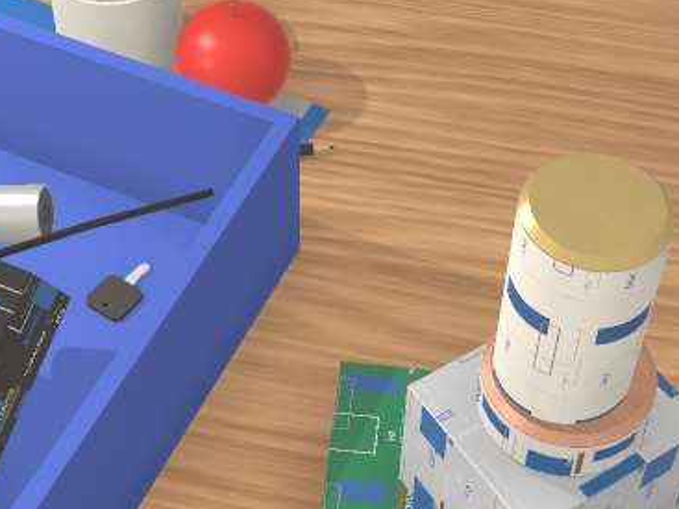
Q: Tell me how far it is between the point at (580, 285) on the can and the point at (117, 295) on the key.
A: I'd say 399 millimetres.
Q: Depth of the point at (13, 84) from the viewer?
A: 990 millimetres or so.
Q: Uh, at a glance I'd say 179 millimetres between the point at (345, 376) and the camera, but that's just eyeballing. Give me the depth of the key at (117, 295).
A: It's roughly 968 millimetres from the lens.
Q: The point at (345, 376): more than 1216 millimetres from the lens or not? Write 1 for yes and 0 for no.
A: 0
